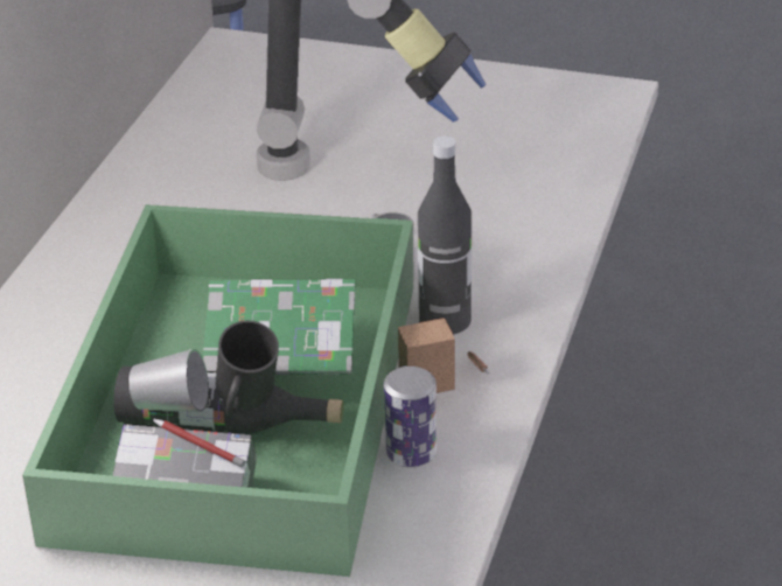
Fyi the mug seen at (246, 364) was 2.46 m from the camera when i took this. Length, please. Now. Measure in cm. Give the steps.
Depth ≈ 246.0 cm (given)
Opposite edges: (243, 408), (250, 320)
Size in the image = √((250 - 243)² + (408 - 320)²) = 88 px
Focal length ≈ 1790 px
Actual size = depth · size in the image / focal length = 246.0 · 88 / 1790 = 12.1 cm
